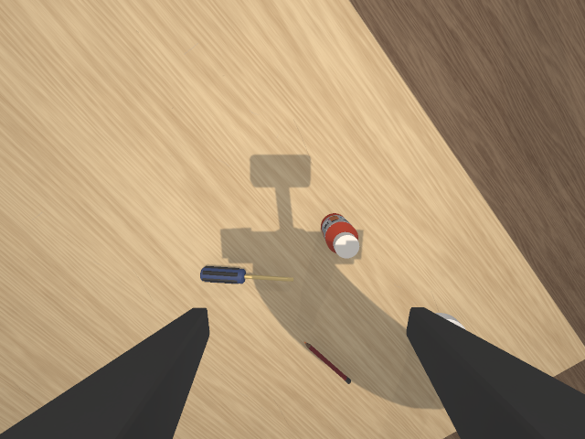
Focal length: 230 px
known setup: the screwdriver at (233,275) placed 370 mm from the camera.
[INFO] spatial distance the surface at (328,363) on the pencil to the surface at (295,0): 572 mm
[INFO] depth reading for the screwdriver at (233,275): 370 mm
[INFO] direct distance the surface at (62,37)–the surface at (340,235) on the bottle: 465 mm
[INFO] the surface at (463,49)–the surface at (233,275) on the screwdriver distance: 1337 mm
